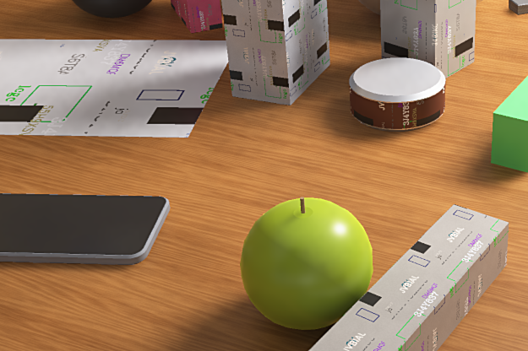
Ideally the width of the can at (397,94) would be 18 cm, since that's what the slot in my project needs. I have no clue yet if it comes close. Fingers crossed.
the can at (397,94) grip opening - 8 cm
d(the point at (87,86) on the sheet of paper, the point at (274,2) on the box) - 22 cm
